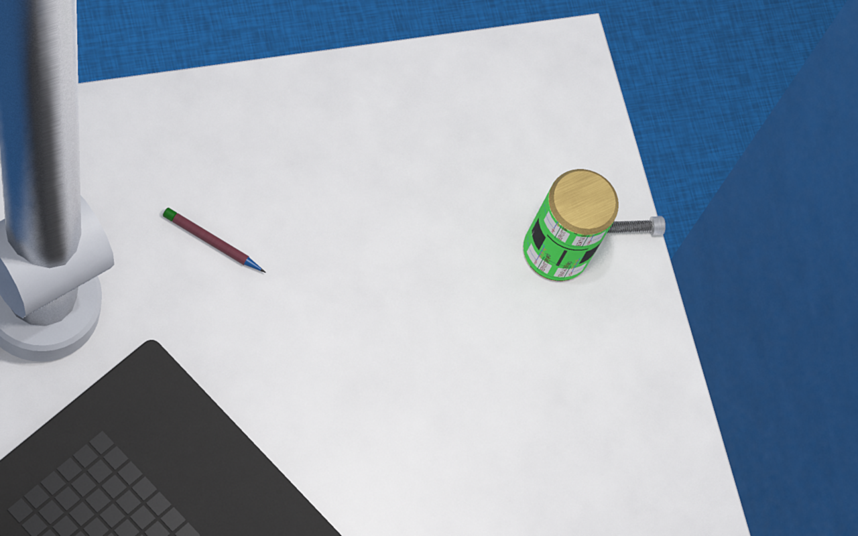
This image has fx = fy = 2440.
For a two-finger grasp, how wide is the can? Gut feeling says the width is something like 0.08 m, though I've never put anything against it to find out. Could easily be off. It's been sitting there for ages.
0.06 m.
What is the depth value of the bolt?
2.36 m.
